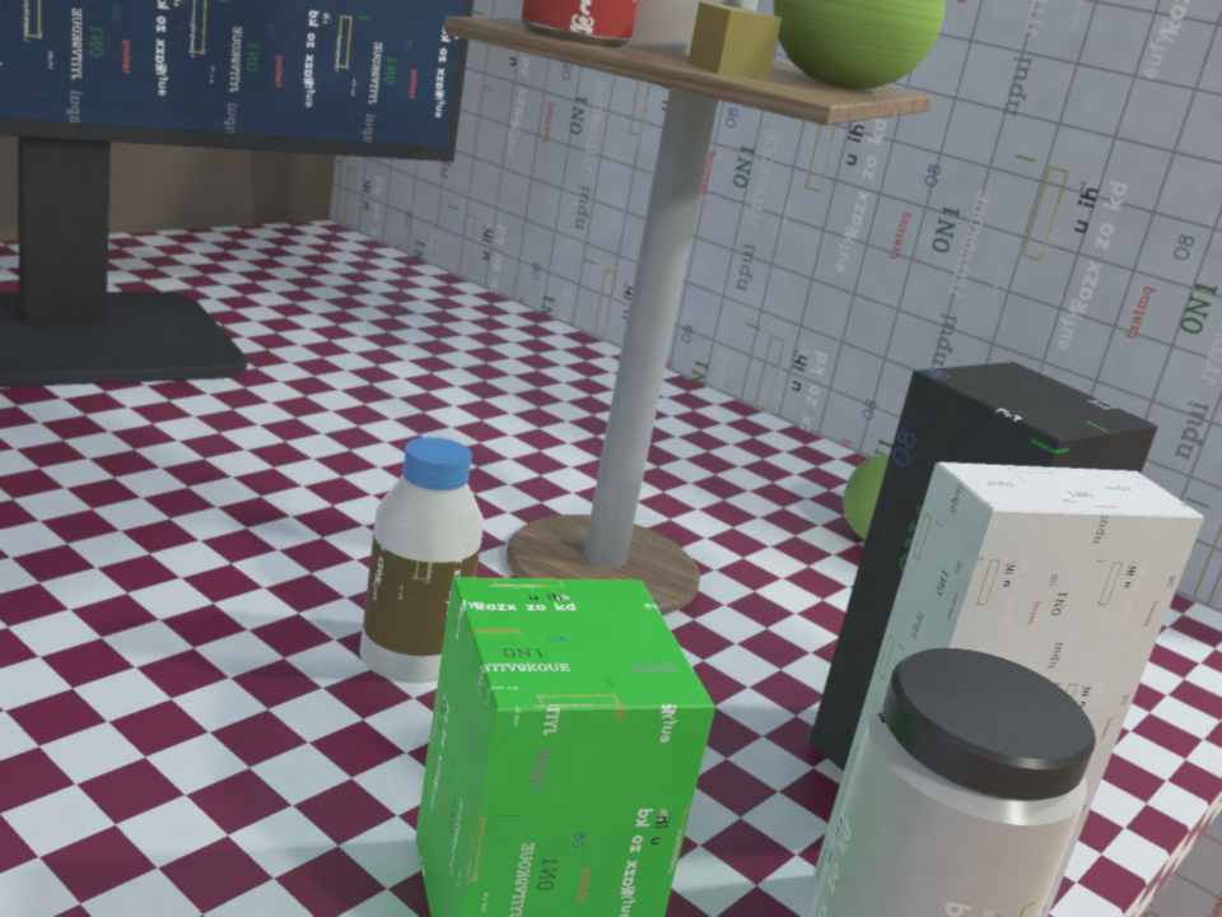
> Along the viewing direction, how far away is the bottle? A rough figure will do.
Depth: 58 cm.
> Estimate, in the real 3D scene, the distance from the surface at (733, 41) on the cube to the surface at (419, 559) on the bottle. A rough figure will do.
My estimate is 27 cm.
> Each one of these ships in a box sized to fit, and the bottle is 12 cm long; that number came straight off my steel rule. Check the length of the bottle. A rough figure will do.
Using the given value, 12 cm.
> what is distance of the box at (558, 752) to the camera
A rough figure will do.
The camera is 41 cm from the box at (558, 752).
